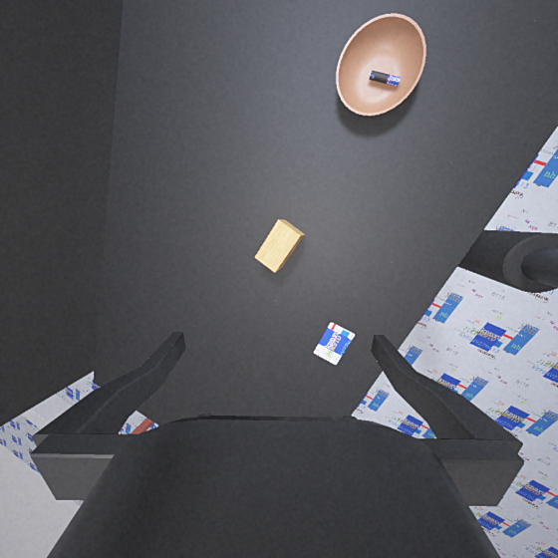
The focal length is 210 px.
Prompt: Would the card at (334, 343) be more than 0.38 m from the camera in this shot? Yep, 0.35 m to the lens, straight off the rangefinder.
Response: no

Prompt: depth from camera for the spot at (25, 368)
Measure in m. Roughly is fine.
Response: about 0.44 m

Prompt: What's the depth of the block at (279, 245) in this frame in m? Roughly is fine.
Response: about 0.3 m

